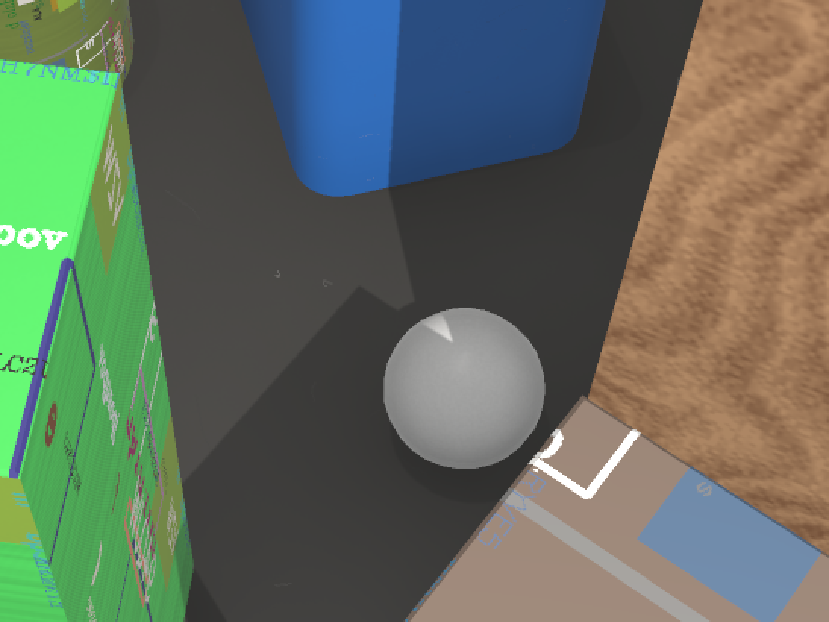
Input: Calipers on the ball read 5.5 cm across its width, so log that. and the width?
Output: 5.5 cm
